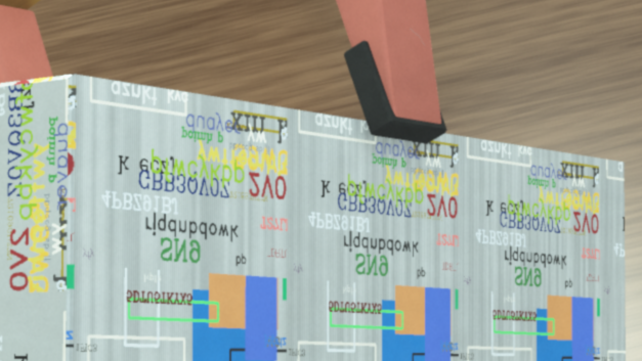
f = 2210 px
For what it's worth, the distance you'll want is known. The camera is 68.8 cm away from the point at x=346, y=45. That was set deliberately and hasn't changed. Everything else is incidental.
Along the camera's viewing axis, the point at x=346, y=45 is 68.8 cm out.
